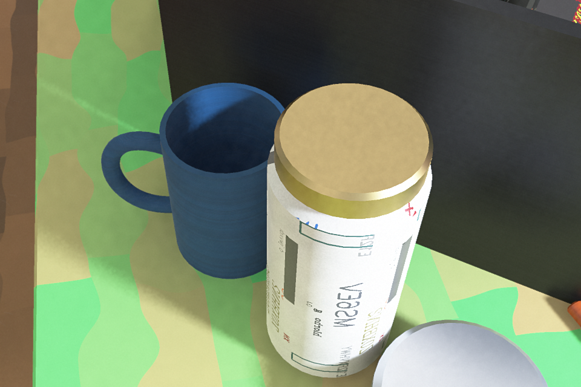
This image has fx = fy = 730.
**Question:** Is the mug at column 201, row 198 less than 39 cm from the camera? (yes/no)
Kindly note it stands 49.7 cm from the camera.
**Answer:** No.

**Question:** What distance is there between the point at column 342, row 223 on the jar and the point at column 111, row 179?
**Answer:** 23.7 cm

